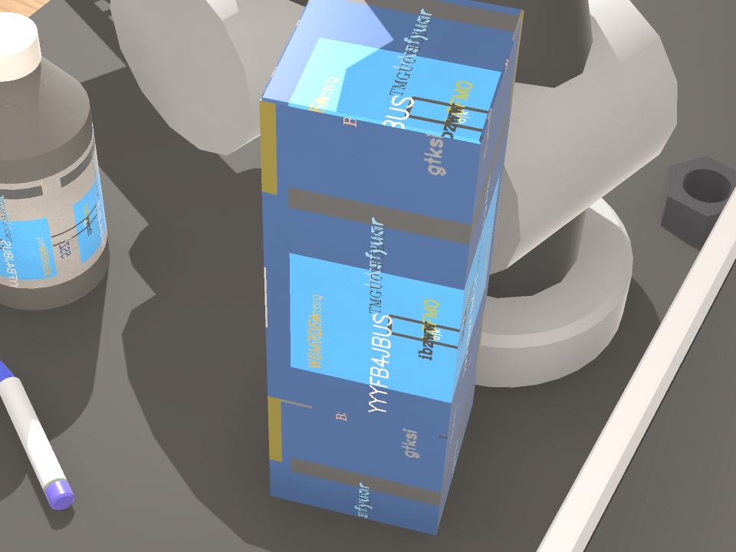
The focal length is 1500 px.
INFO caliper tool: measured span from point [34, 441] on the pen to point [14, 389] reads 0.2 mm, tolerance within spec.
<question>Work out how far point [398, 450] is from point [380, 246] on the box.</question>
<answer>111 mm</answer>
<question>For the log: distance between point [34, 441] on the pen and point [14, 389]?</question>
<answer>About 31 mm, going by the photo. Is 0.2 mm a typo?</answer>
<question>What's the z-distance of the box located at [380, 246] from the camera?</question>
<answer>506 mm</answer>
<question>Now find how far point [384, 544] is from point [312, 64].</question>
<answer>223 mm</answer>
